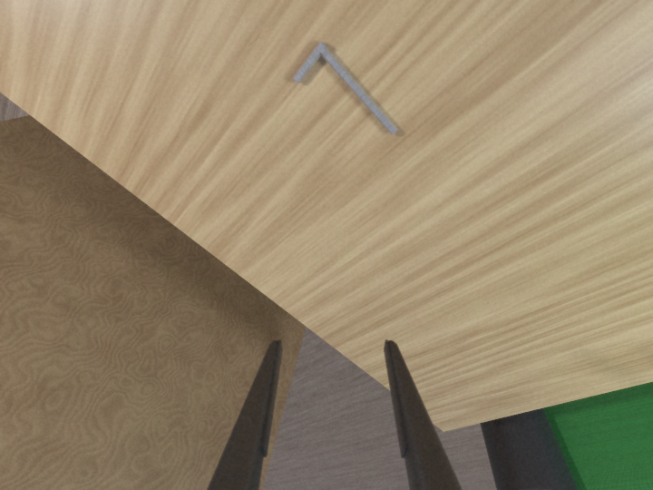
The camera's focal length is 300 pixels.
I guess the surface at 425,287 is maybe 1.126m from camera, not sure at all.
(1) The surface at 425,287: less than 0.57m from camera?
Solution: yes
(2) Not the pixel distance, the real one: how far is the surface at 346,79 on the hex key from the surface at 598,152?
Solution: about 0.136m
